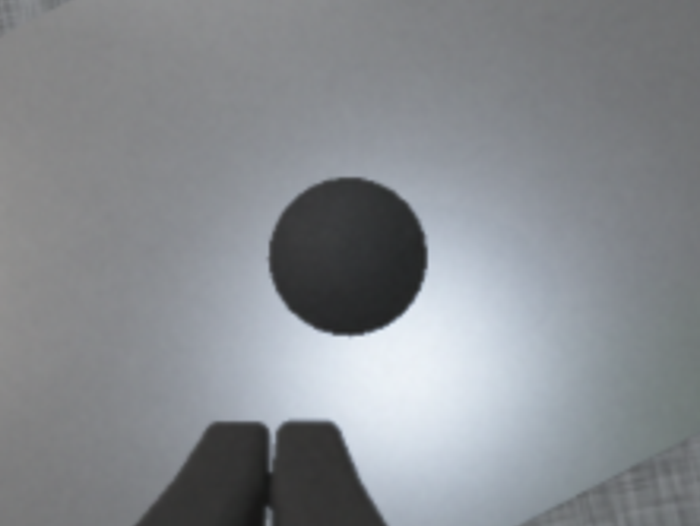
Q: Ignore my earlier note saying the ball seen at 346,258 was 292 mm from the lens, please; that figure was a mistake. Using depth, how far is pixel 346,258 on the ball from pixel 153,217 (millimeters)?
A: 101
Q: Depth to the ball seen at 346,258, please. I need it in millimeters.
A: 350
